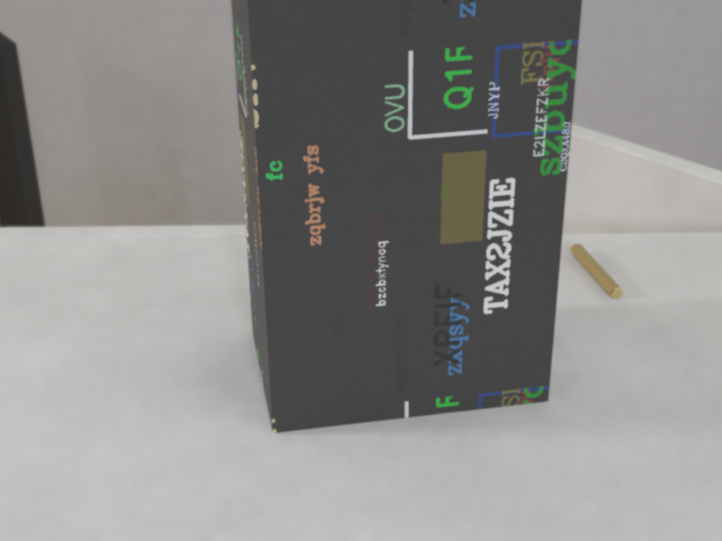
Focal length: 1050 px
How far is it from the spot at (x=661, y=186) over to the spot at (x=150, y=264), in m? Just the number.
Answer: 0.286
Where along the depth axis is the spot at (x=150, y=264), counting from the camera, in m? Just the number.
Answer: 0.475
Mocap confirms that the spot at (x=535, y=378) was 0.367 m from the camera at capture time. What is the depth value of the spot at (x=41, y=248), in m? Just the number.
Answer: 0.491
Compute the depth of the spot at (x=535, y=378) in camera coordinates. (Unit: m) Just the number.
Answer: 0.367
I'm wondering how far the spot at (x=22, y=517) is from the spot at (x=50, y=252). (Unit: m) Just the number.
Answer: 0.192
